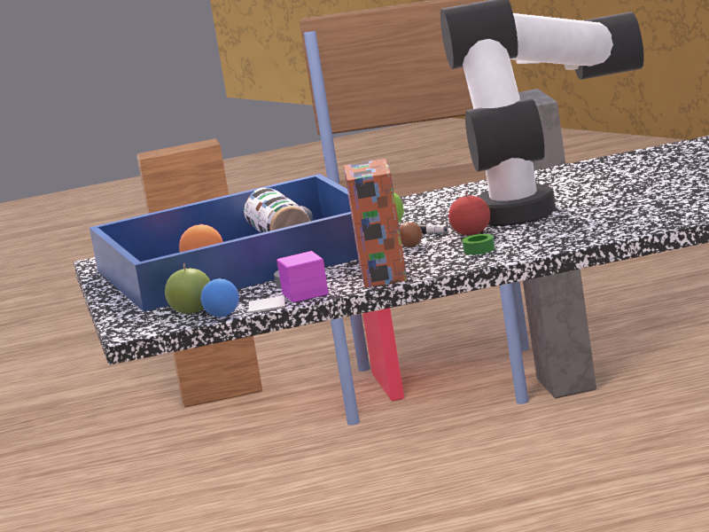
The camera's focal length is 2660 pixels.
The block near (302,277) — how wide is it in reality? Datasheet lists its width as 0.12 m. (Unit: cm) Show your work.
Physical size ≈ 12.0 cm (given)
Answer: 12.0 cm
